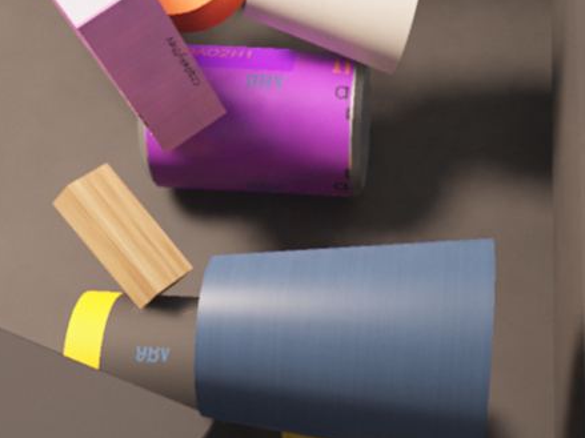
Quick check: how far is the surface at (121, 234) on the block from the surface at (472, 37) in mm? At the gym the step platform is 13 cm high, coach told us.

roughly 280 mm

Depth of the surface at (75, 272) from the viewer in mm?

roughly 643 mm

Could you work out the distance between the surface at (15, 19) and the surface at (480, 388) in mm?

roughly 448 mm

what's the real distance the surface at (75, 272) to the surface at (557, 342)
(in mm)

roughly 248 mm

